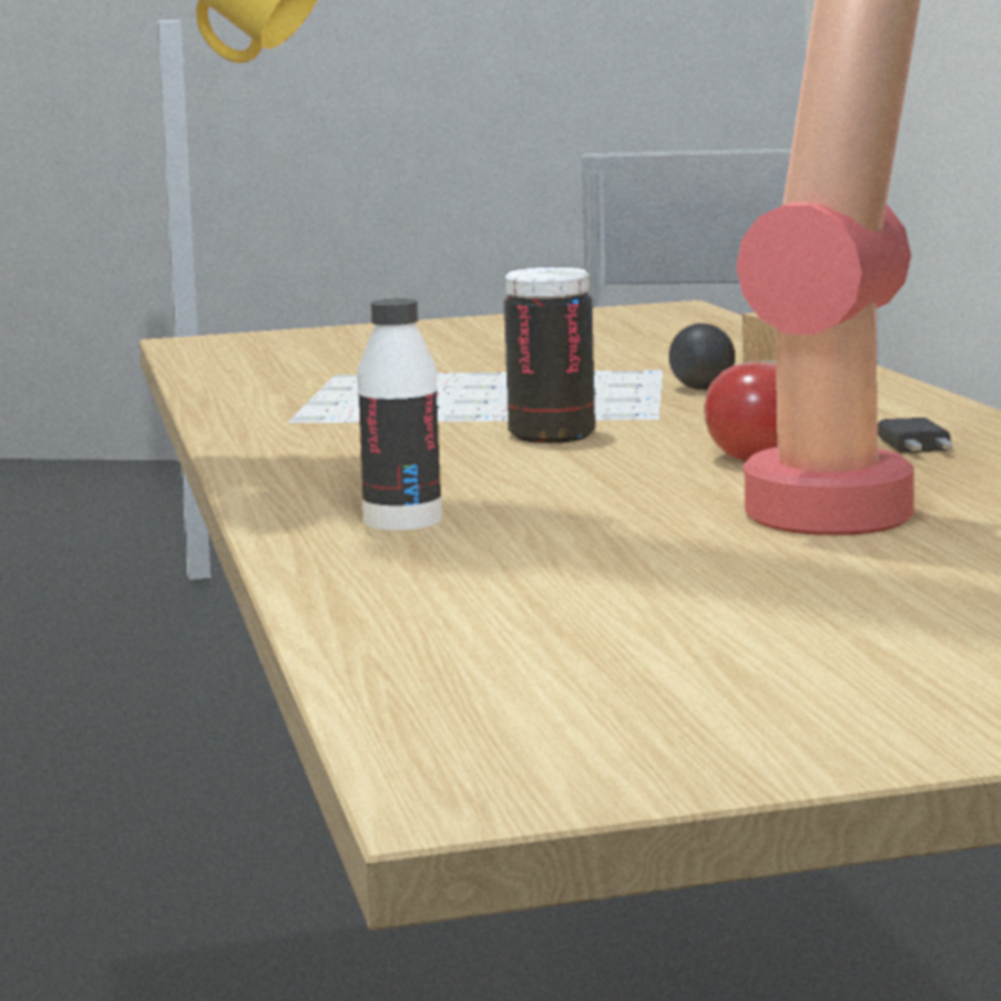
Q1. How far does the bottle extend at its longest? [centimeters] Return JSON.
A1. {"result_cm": 14}

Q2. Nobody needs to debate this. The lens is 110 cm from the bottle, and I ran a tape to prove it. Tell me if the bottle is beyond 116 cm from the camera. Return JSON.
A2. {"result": false}

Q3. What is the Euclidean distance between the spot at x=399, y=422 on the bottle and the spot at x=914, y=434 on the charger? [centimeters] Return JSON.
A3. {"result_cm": 37}

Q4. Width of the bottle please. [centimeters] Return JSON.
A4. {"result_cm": 5}

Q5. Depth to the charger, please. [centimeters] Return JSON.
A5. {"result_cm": 125}

